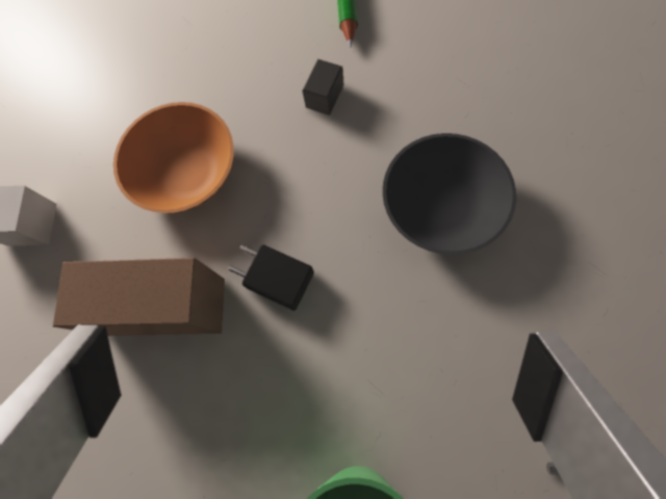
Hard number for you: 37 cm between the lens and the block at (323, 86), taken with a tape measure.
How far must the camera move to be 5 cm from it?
It works out to 32 cm.
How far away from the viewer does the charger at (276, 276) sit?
33.5 cm.
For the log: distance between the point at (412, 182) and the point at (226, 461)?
25.7 cm
